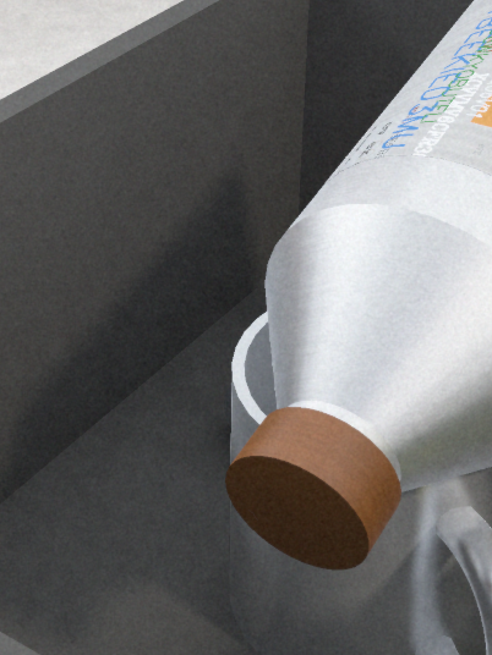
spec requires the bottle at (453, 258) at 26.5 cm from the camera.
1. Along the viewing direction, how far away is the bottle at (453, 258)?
22.6 cm
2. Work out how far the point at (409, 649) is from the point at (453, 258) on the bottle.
11.5 cm
